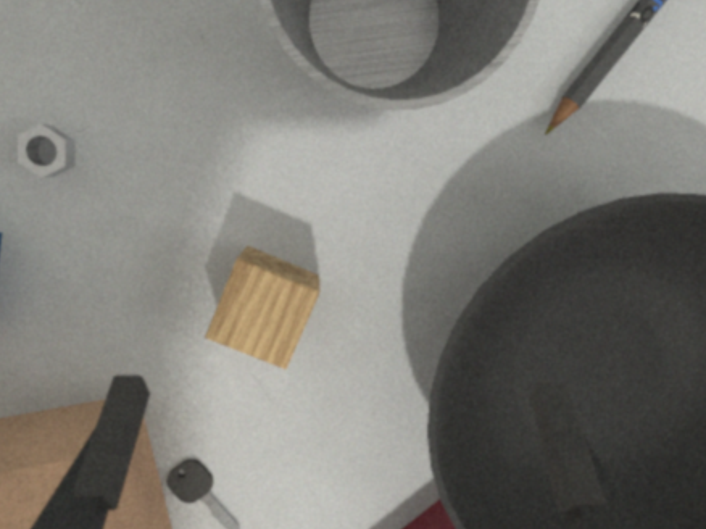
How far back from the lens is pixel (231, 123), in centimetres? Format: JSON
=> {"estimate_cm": 23.8}
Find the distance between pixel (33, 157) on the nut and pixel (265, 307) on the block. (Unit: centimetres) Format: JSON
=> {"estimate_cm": 12}
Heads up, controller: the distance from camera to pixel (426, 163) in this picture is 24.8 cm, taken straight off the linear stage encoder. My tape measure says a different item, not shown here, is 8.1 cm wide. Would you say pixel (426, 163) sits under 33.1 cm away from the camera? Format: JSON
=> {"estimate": true}
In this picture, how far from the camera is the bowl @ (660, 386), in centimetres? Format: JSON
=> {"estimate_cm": 27.2}
